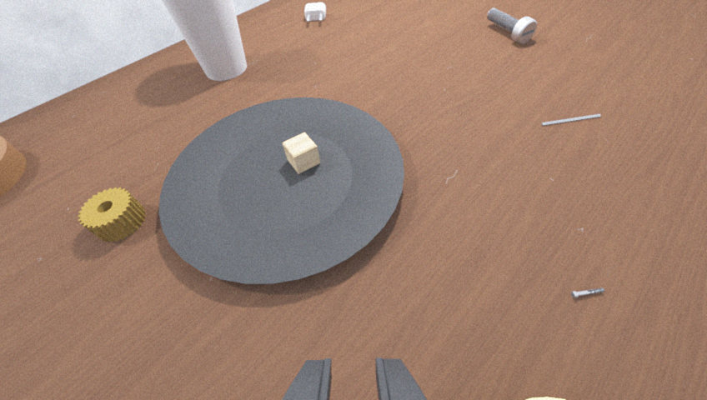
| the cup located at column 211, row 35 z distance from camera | 38.4 centimeters |
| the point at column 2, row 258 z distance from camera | 28.7 centimeters |
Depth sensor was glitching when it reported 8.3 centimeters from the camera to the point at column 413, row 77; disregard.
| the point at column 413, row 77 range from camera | 41.1 centimeters |
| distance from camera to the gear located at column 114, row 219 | 27.7 centimeters |
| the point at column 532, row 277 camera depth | 24.6 centimeters |
